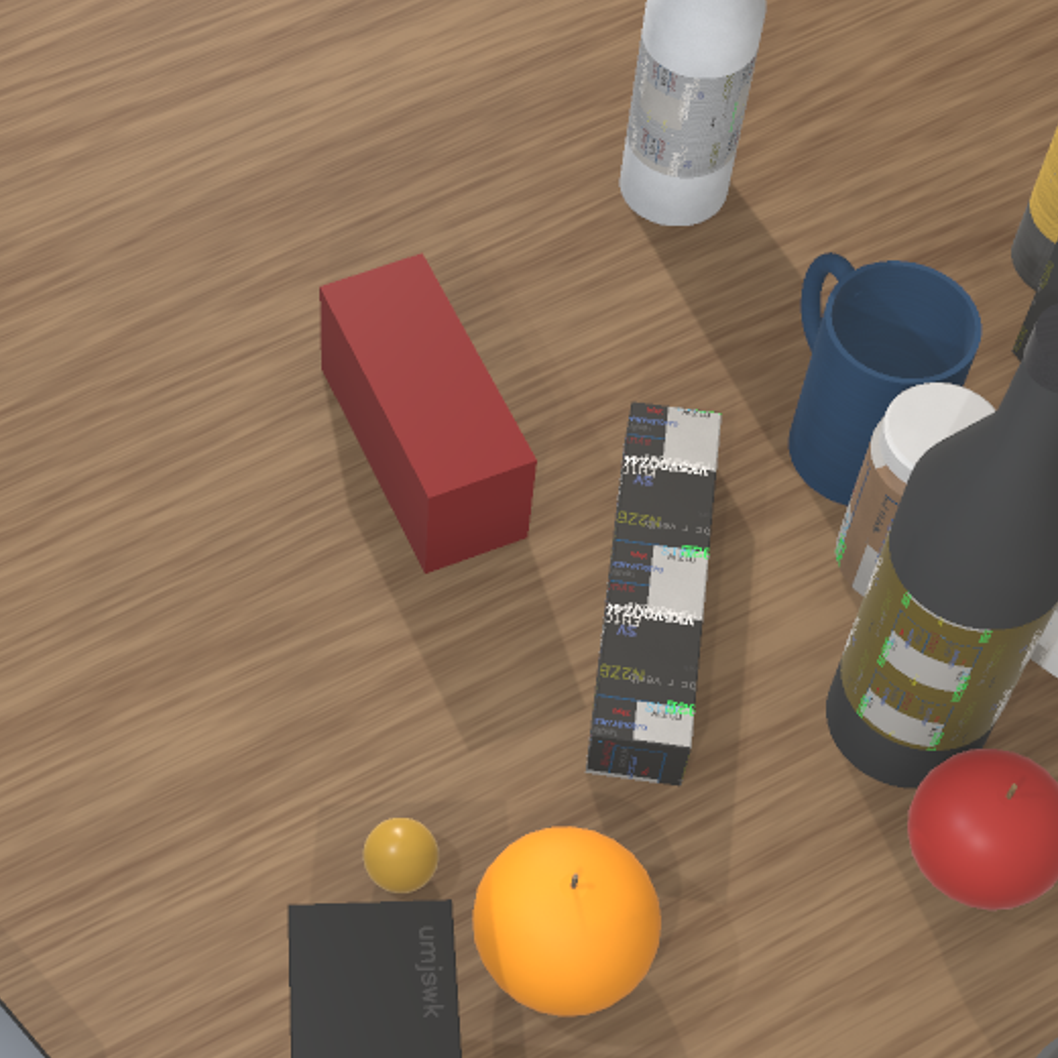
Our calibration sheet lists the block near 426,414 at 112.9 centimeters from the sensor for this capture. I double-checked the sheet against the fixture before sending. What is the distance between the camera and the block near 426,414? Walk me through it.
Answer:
Depth ≈ 112.9 cm (from the question)
So the depth is 112.9 cm.
